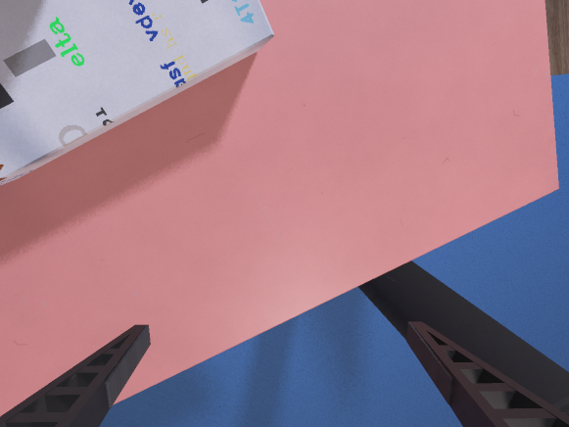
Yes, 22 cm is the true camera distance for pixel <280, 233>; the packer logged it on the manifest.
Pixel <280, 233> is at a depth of 22 cm.
